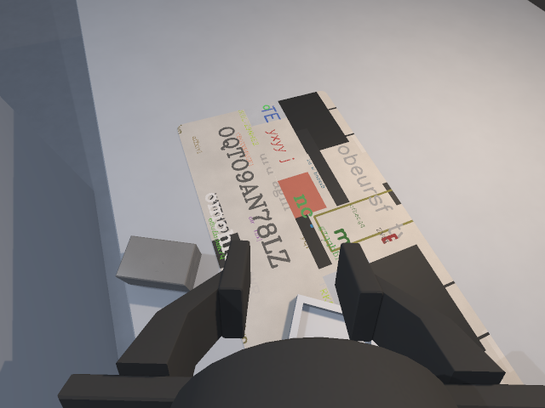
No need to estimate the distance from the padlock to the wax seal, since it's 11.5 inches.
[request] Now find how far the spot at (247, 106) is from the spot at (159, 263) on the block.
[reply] 11 inches
